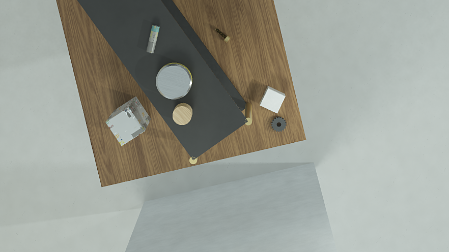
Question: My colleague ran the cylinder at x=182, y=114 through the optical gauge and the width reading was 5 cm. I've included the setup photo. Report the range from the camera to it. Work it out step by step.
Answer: Physical size = 5.0 cm, as given
Endpoints: (172, 114), (192, 114)
Size in the image = 192 - 172 = 20 px
Focal length ≈ 1330 px
Depth = focal length * physical size / size in the image = 1330 * 5.0 / 20 = 332.5 cm
